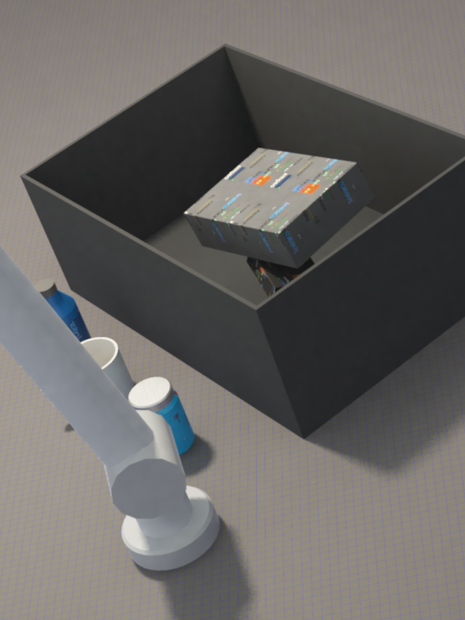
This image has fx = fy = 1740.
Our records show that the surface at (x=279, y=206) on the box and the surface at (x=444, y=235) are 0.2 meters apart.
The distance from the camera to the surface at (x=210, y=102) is 2.5 meters.
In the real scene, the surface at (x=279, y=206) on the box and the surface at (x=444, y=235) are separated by 0.2 meters, point to point.
